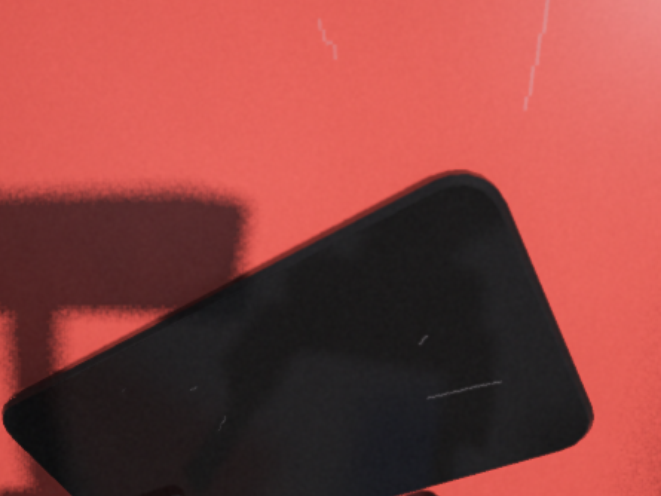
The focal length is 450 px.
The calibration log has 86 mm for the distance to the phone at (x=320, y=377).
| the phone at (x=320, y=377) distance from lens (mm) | 86 |
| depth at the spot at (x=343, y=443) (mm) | 91 |
